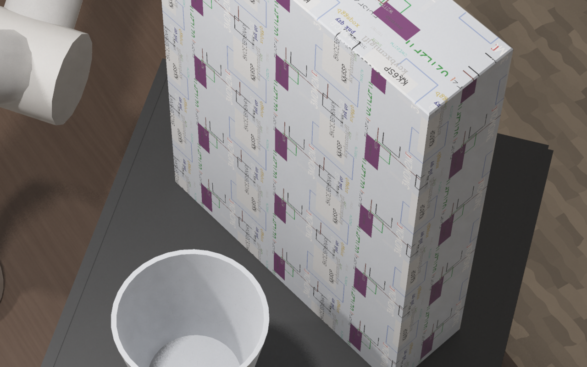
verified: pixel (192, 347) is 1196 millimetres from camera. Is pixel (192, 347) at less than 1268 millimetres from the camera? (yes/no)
Yes.
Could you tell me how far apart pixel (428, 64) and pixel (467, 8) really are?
Straight line: 1908 millimetres.
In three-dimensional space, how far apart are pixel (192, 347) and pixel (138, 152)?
I get 161 millimetres.
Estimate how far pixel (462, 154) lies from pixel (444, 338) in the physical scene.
Straight line: 233 millimetres.
